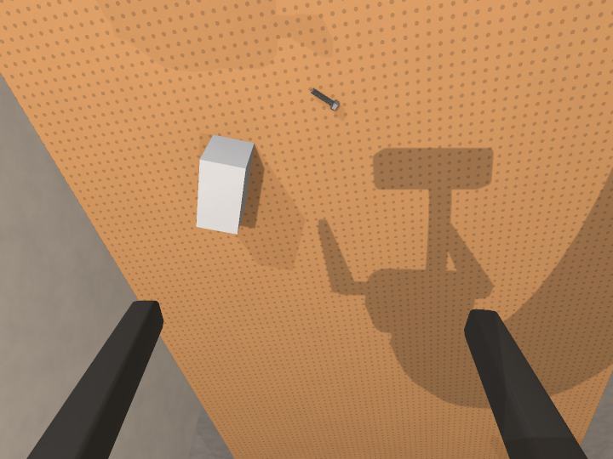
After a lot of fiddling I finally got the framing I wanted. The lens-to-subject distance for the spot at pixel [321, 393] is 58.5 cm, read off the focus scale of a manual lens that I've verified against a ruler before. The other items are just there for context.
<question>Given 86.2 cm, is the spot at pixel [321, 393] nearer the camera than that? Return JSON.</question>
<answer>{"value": true}</answer>
